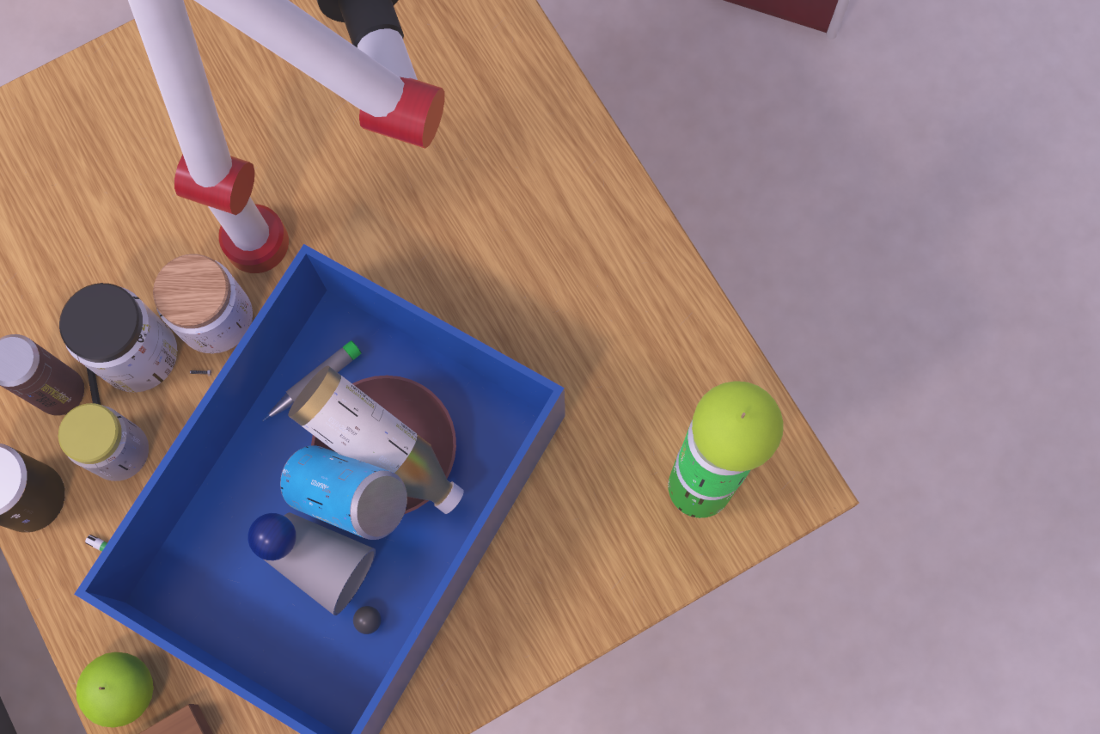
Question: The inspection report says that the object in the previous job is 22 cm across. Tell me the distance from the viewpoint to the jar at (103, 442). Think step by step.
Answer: True size ≈ 6.5 cm
Edges: (88, 470), (118, 413)
Size in the image = sqrt((118 - 88)^2 + (470 - 413)^2) = 64 px
Focal length ≈ 1350 px
Depth = focal length * true size / size in the image = 1350 * 6.5 / 64 = 137.1 cm
